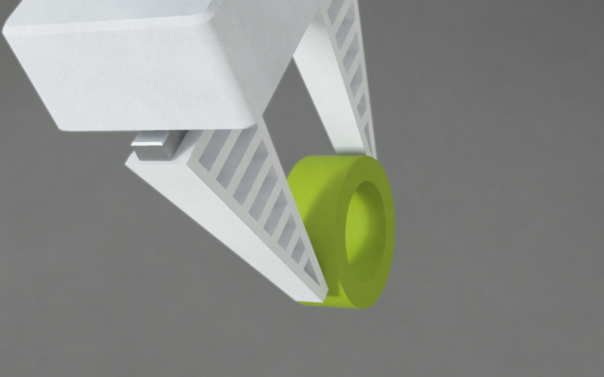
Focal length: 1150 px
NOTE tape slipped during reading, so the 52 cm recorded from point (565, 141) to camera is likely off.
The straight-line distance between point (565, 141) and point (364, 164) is 33 cm.
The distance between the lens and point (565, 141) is 66 cm.
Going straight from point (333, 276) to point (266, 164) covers 5 cm.
